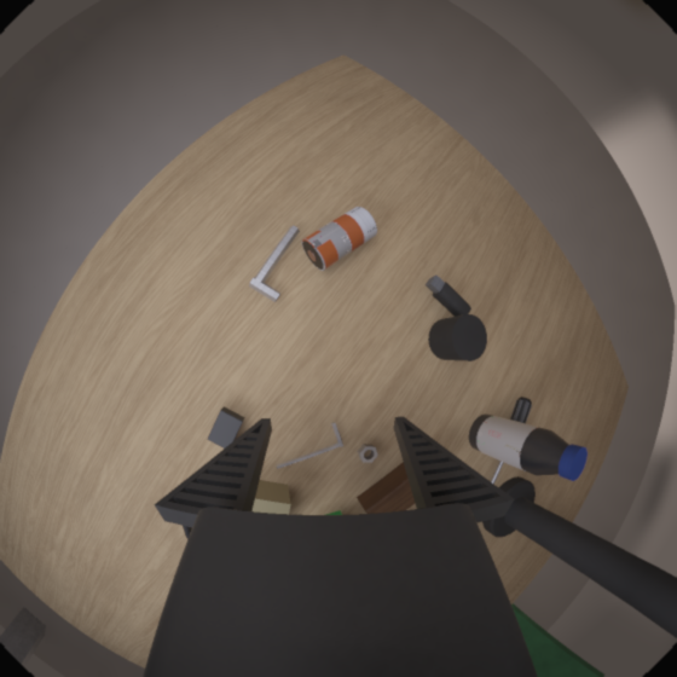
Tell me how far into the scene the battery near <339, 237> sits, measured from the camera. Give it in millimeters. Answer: 224 mm
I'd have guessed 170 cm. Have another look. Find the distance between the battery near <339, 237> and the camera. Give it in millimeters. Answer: 224 mm
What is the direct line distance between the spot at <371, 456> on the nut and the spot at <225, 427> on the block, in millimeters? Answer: 136 mm
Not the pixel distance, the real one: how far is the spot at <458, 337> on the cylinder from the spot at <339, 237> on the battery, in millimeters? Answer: 136 mm
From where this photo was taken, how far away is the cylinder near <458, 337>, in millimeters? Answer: 236 mm
